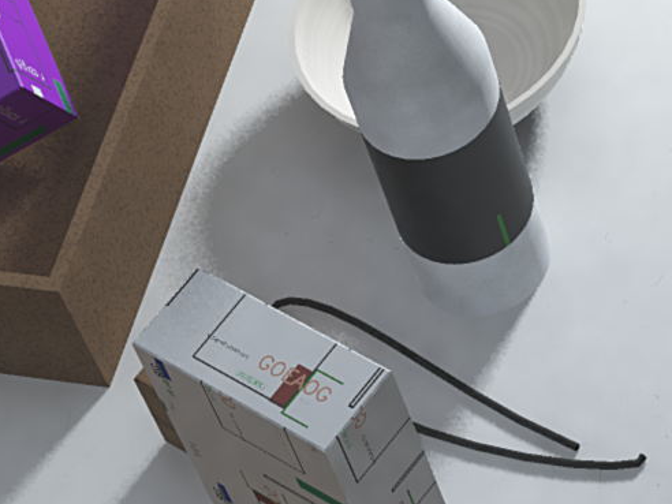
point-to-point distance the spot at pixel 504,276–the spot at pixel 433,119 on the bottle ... 0.12 meters
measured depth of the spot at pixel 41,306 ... 1.46 meters
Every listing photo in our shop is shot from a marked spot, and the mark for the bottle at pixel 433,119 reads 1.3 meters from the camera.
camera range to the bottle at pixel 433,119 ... 1.3 meters
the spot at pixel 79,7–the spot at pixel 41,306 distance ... 0.21 meters
